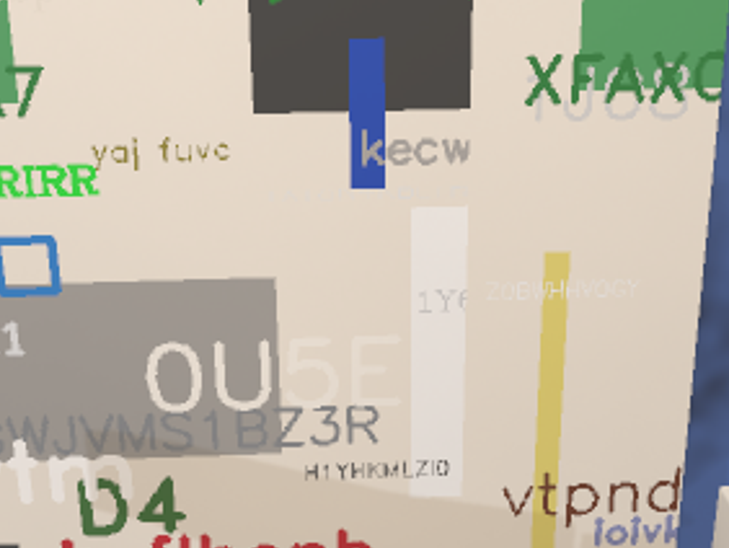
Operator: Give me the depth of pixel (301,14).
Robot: 14.4 cm
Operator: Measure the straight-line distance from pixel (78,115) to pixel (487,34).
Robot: 6.2 cm
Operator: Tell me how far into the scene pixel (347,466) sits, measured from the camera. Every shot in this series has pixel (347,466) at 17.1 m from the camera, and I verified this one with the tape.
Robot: That 17.1 m doesn't fit this picture. I'd estimate 17.1 cm.
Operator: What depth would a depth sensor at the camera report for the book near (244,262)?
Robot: 15.7 cm
